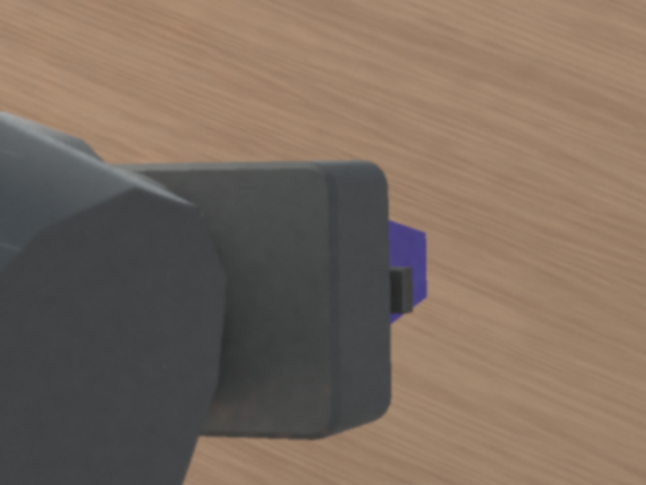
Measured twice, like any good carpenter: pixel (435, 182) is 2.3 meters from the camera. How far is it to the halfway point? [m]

1.15 meters

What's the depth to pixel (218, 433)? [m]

0.517 meters

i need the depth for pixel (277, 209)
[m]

0.508 meters

